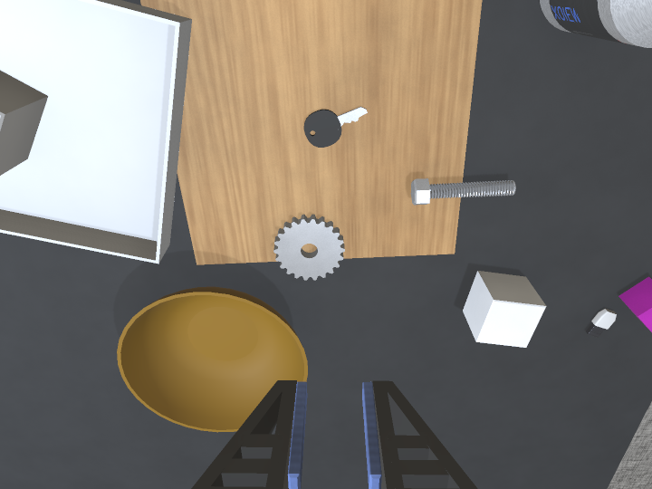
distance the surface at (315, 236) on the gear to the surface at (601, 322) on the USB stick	10.9 inches
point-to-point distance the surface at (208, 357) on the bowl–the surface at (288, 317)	3.5 inches
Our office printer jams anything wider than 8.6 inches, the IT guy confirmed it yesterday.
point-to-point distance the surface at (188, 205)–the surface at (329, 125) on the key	5.1 inches
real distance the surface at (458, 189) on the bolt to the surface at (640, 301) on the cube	7.9 inches
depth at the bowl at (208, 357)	17.5 inches
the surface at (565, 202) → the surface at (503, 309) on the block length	3.9 inches
